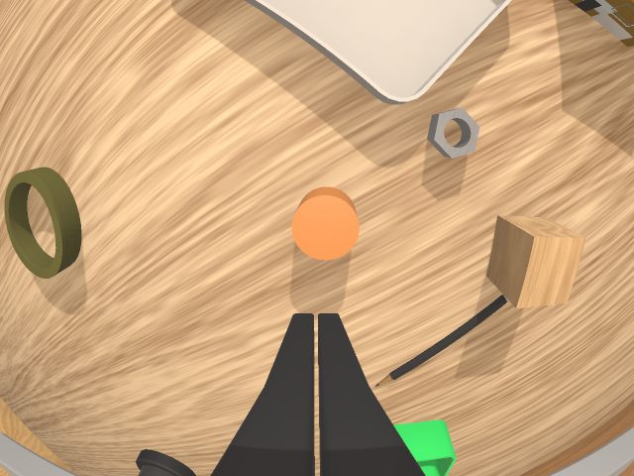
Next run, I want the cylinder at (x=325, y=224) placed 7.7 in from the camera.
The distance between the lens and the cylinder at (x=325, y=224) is 6.1 in.
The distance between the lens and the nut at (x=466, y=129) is 6 in.
